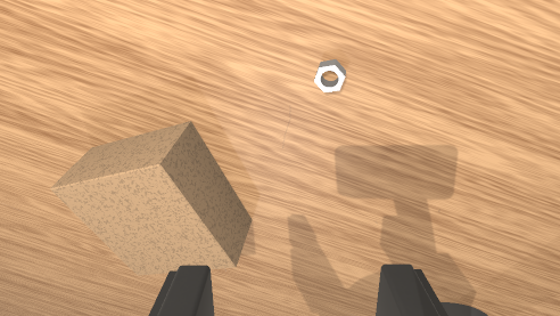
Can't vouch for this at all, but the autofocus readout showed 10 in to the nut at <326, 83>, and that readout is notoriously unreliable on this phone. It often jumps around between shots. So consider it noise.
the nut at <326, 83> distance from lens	8.2 in
